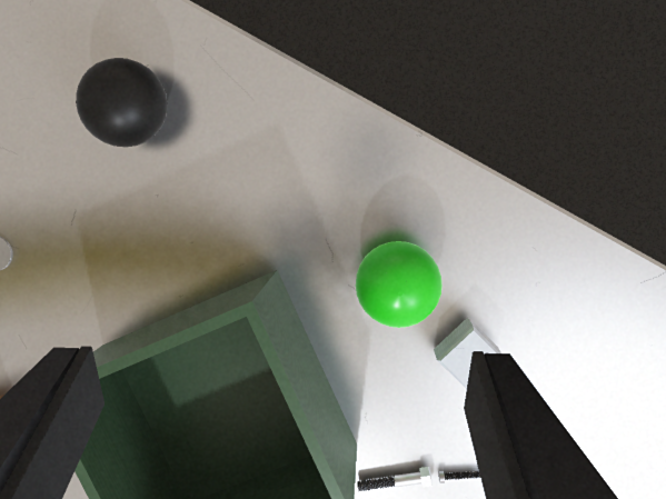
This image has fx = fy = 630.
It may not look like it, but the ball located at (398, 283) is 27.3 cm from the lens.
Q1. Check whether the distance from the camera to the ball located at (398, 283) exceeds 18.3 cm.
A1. Yes

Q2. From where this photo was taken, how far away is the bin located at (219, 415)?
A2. 32.6 cm

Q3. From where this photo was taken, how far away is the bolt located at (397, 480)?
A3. 32.1 cm

